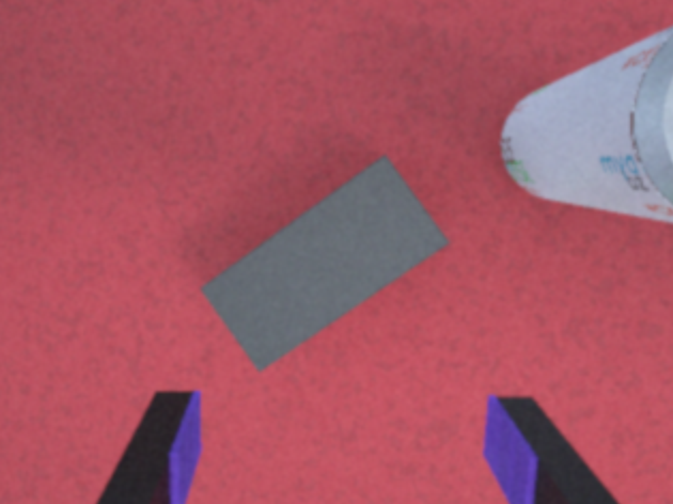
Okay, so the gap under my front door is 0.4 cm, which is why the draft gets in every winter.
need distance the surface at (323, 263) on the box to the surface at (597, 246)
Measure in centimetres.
13.4
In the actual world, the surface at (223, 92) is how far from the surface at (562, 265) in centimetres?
18.8
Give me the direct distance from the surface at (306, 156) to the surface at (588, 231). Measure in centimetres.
14
